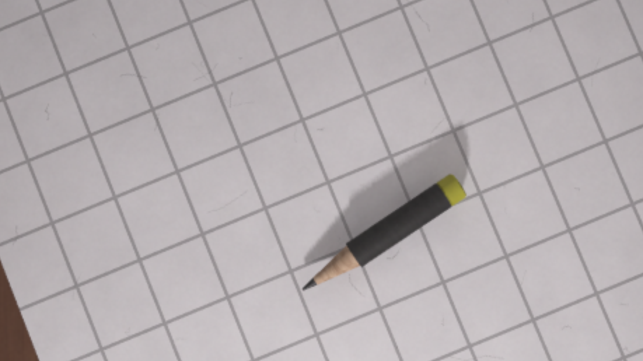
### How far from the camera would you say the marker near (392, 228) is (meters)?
0.346

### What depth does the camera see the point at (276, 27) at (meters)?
0.375

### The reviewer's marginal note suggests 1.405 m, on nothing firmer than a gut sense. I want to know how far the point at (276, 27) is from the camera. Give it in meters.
0.375

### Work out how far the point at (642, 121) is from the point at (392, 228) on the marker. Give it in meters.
0.159

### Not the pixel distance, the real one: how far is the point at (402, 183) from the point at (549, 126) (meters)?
0.092

